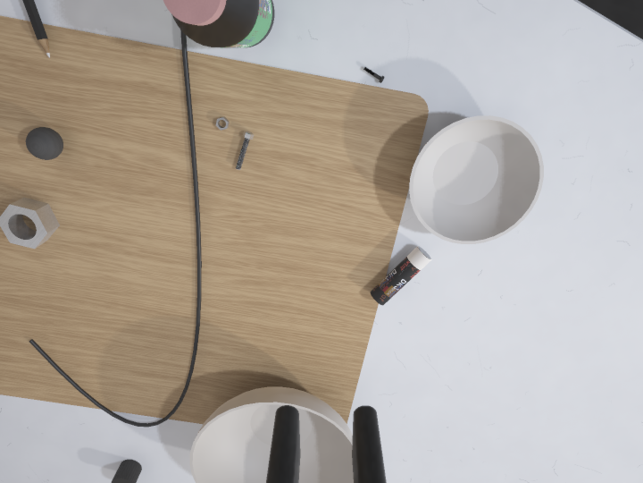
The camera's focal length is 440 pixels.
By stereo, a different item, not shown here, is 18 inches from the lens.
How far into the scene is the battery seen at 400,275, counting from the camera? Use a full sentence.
Seen from the camera, the battery seen at 400,275 lies at a depth of 16 inches.

